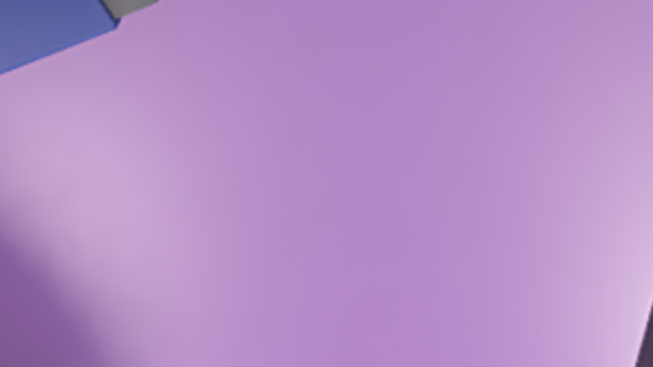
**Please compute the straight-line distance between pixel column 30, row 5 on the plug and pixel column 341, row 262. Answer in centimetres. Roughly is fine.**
9 cm.

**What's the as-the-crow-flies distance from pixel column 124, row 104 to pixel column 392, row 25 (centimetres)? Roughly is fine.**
6 cm.

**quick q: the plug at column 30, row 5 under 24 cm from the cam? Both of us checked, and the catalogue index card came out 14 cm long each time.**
Yes.

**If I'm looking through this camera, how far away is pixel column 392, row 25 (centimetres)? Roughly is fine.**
18 cm.

